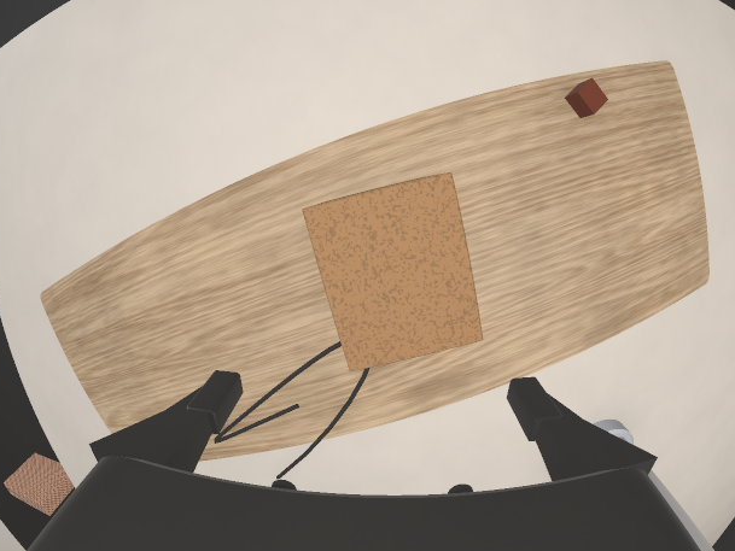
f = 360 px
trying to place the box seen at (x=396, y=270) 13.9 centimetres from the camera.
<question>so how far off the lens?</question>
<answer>15.8 centimetres</answer>
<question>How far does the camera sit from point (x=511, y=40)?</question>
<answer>20 centimetres</answer>
